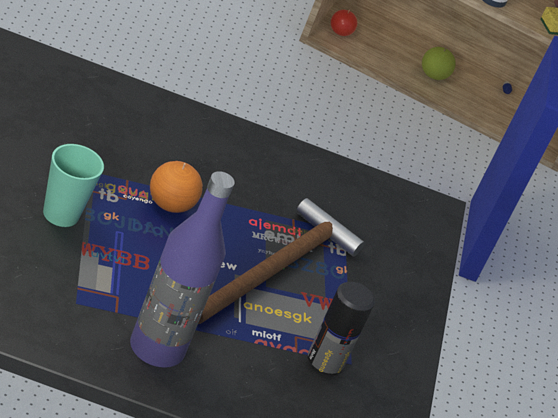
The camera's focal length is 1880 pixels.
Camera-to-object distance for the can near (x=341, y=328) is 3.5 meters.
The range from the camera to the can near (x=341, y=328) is 3.5 meters.
